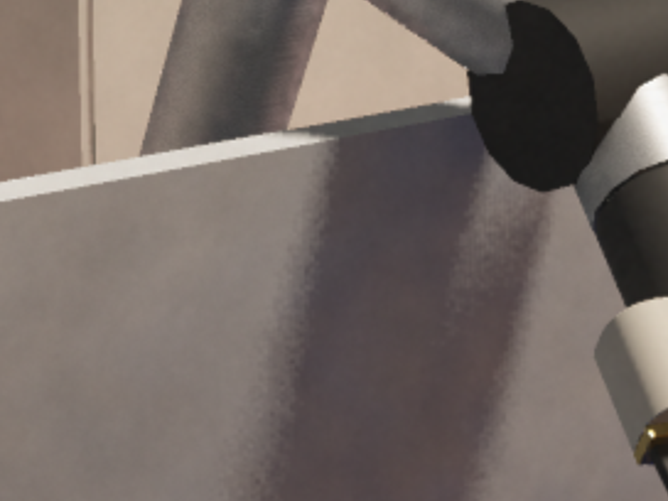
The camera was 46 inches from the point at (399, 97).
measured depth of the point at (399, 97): 46 inches
